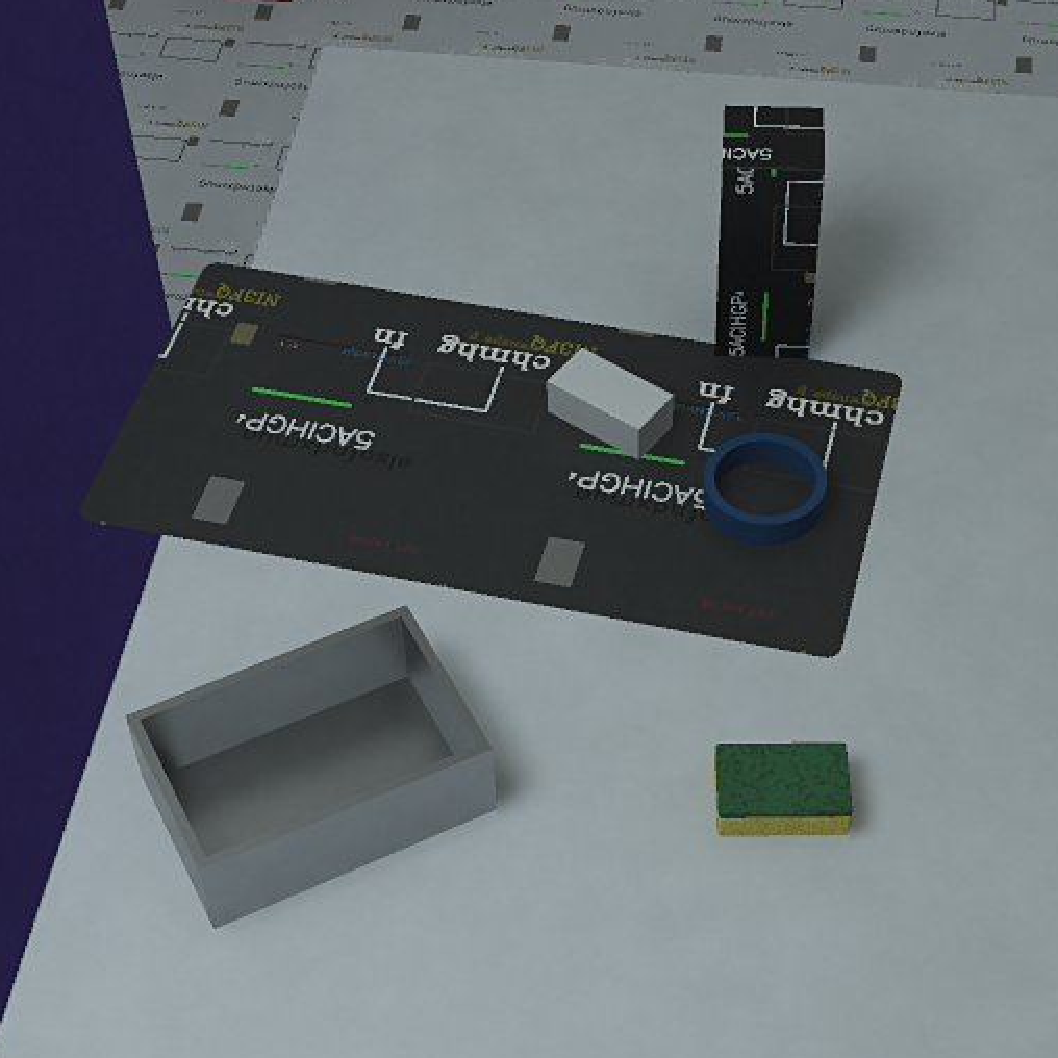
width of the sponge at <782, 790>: 0.06m
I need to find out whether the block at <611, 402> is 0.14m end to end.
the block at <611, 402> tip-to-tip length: 0.1m
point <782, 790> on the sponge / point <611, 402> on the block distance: 0.37m
